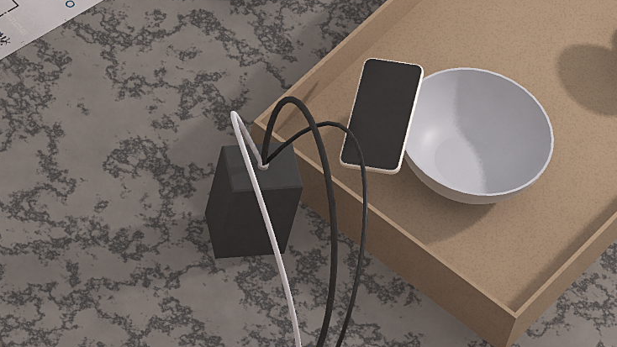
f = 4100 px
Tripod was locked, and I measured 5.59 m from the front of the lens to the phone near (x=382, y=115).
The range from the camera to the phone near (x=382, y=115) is 5.59 m.
